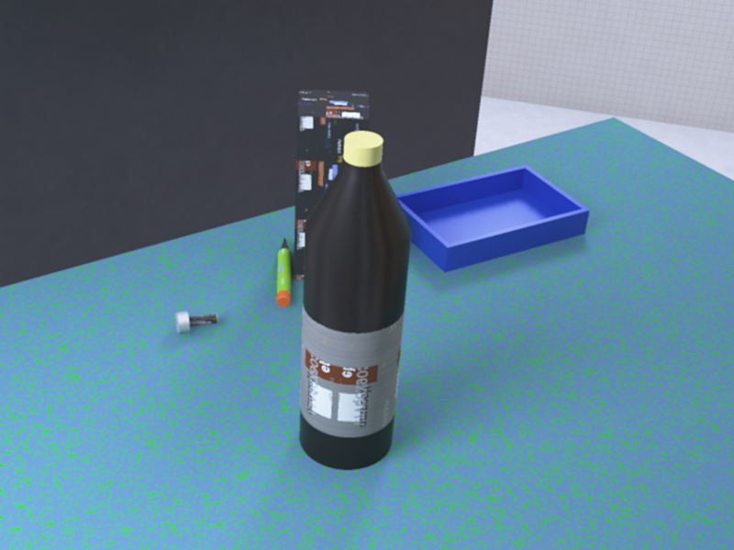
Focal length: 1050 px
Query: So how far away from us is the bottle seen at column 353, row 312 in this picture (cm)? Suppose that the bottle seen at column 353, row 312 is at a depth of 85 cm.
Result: 85
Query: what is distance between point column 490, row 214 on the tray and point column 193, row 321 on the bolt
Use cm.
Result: 44.1
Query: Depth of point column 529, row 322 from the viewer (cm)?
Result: 115.6
